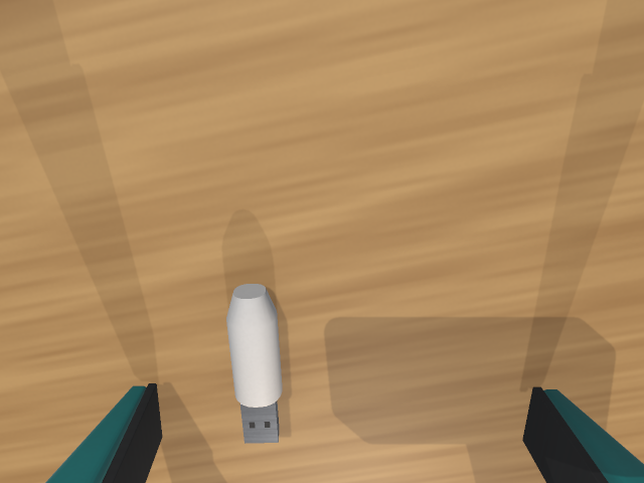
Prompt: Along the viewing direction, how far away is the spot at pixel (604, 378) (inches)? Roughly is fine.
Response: 5 inches

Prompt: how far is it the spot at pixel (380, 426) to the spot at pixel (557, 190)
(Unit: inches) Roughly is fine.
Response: 3 inches

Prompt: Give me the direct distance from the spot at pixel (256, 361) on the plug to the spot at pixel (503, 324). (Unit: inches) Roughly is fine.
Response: 2 inches

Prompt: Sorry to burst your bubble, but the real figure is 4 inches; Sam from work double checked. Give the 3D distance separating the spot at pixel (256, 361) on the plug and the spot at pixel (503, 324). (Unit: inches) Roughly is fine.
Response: 4 inches

